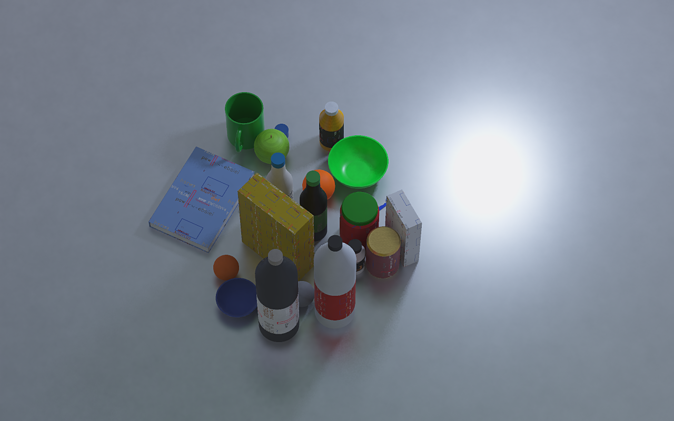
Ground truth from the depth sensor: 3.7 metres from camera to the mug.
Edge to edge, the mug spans 0.07 metres.
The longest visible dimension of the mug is 0.11 metres.
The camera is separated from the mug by 3.7 metres.
